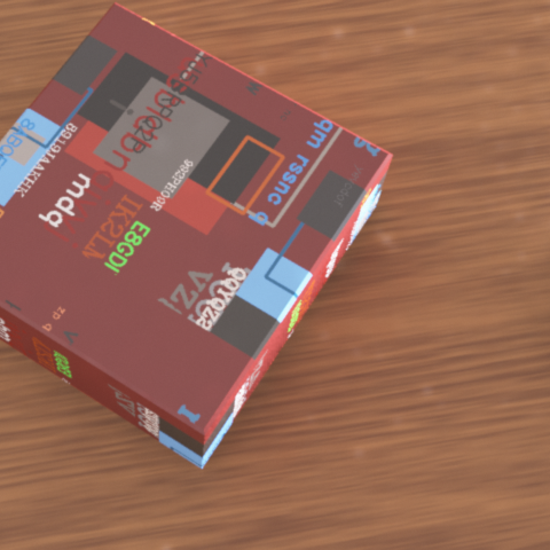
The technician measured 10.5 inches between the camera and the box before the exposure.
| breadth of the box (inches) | 3.1 |
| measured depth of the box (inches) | 10.5 |
